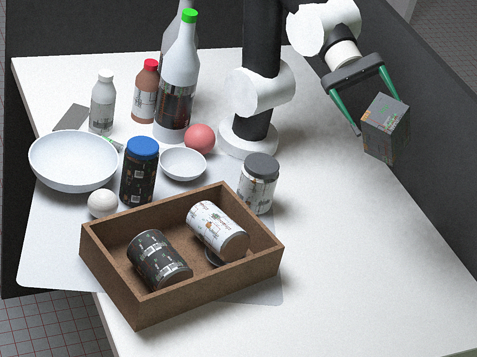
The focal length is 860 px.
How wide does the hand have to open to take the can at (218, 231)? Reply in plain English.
0.2 feet
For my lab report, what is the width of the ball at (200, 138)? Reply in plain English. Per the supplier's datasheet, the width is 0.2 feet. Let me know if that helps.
Based on your figure, 0.2 feet.
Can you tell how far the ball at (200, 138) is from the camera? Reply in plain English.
The depth is 5.6 feet.
